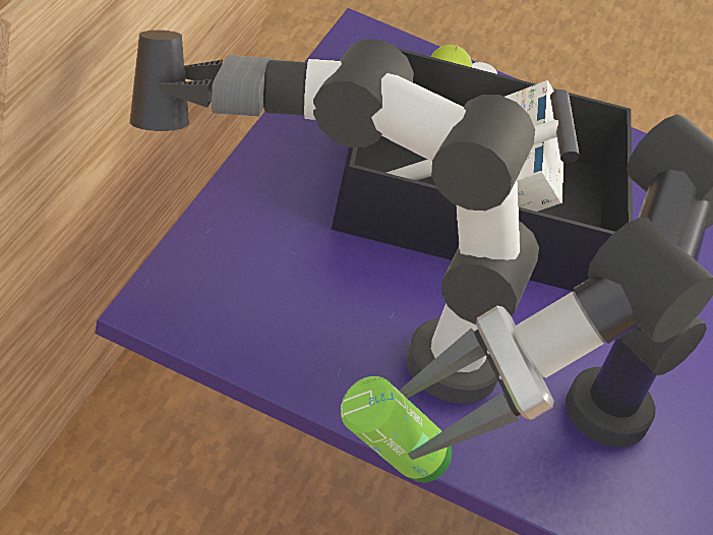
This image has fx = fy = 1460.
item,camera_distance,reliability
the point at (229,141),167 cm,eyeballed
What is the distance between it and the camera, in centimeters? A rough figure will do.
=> The camera sees the point at (229,141) at a depth of 270 cm.
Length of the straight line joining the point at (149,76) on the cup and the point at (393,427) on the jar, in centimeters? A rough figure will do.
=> The segment joining the point at (149,76) on the cup and the point at (393,427) on the jar has a length of 57 cm.
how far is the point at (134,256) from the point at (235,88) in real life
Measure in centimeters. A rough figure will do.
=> The direct distance between the point at (235,88) and the point at (134,256) works out to 77 cm.
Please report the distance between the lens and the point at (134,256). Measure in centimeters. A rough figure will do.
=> The range from the camera to the point at (134,256) is 243 cm.
